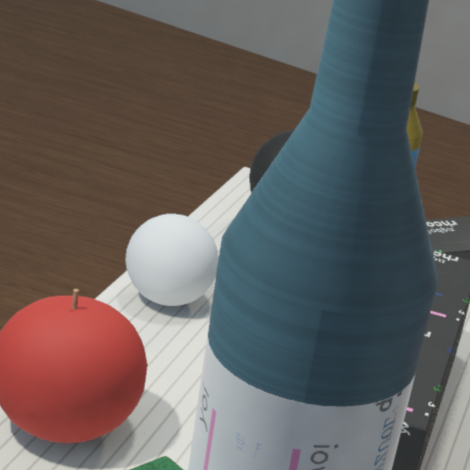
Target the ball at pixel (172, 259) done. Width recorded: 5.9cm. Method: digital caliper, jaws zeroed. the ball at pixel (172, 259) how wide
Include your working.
Actual size ≈ 5.9 cm (as stated)
No estimate is needed, so the answer is 5.9 cm.
